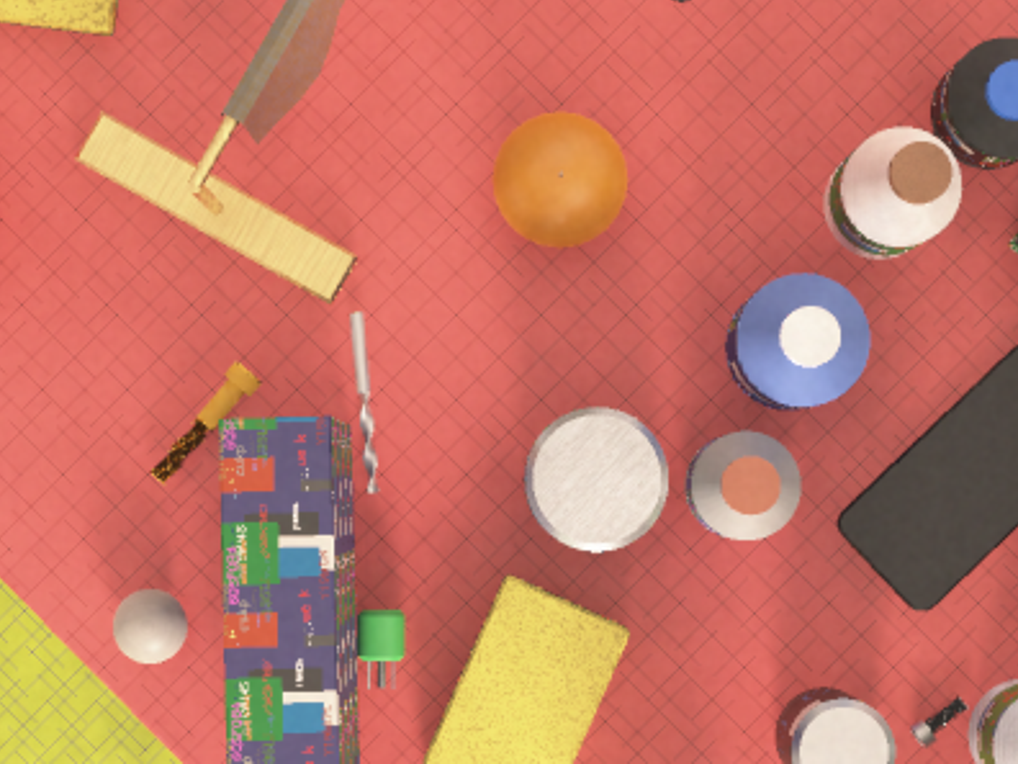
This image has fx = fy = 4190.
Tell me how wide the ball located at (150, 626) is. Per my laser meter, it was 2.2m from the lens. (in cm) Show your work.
Distance = 220.0 cm (from the question)
Opposite edges: (114, 626), (186, 626)
Apparent size = 186 - 114 = 72 px
Physical size = distance * apparent size / focal length = 220.0 * 72 / 4190 = 3.8 cm
